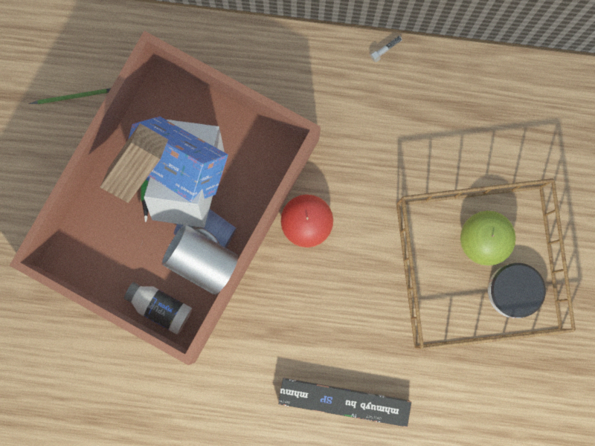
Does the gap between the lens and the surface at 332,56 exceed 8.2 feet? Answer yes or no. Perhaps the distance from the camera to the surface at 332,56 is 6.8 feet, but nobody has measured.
no

